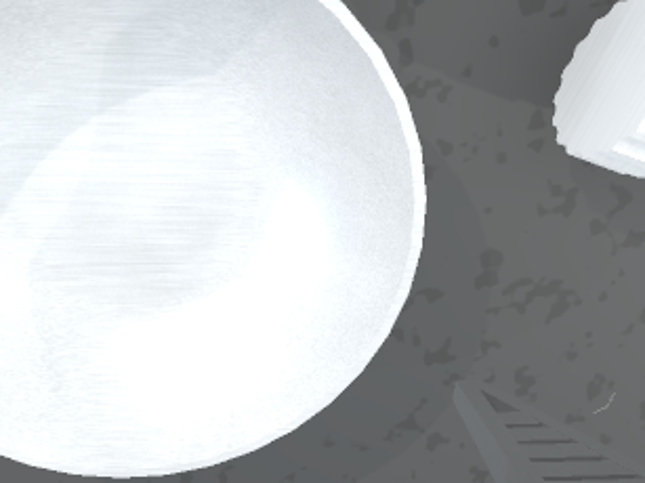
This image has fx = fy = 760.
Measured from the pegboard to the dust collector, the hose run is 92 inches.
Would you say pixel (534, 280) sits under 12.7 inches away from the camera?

Yep.

